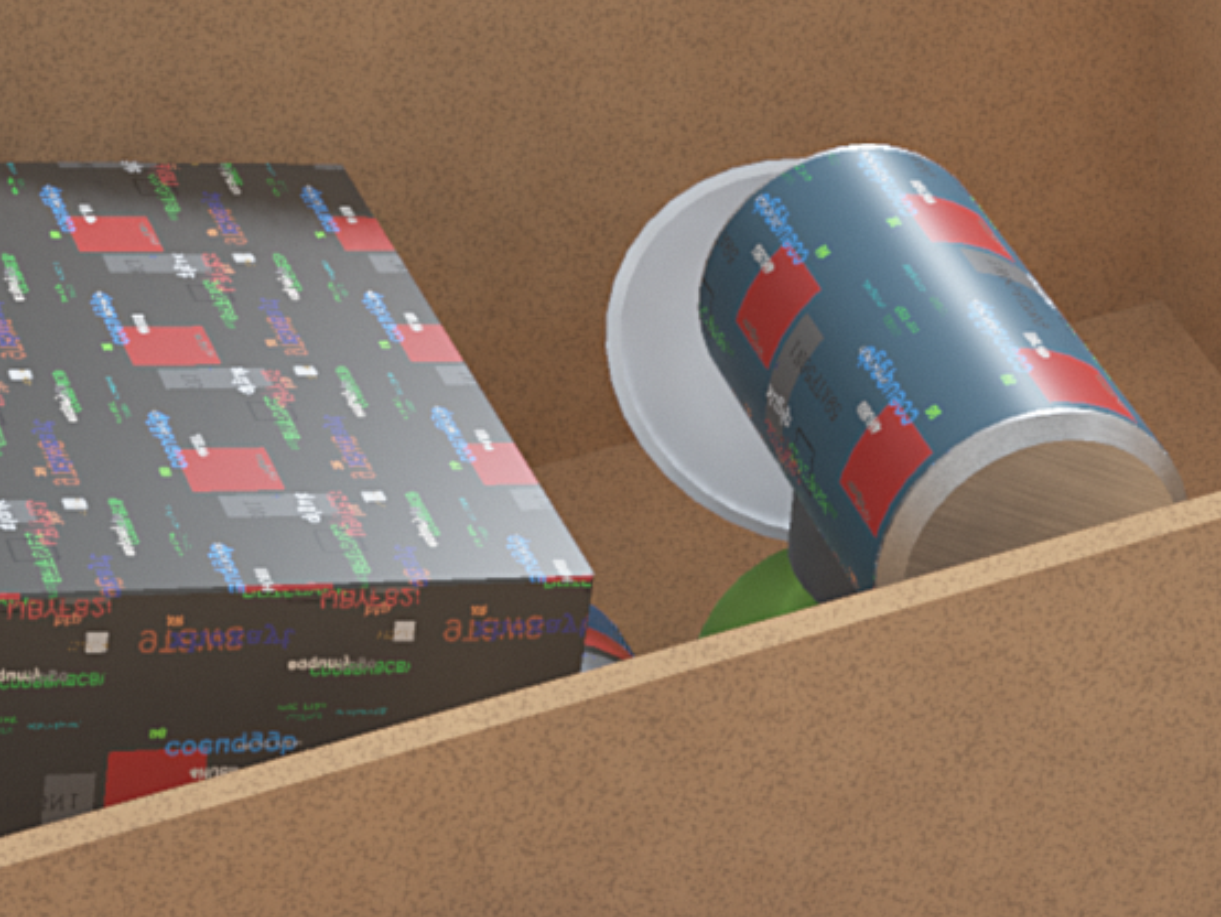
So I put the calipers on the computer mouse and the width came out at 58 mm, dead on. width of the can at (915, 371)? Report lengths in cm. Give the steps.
Distance ≈ 91.1 cm
Opposite edges: (779, 463), (1046, 296)
Apparent size = √((1046 − 779)² + (463 − 296)²) = 315 px
Focal length ≈ 4510 px
Actual size = distance × apparent size ÷ focal length = 91.1 × 315 ÷ 4510 = 6.4 cm
